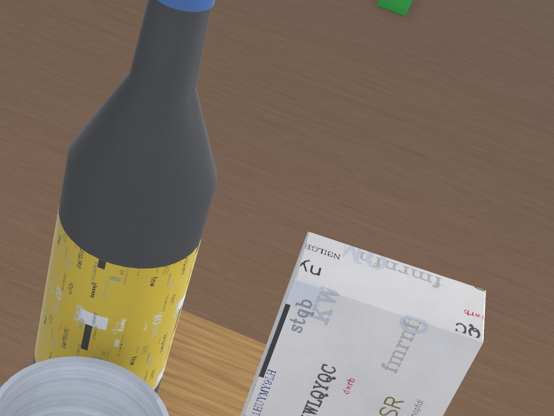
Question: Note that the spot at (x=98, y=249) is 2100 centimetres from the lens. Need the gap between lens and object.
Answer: About 52.1 centimetres, going by the photo. Is 2100 centimetres a typo?

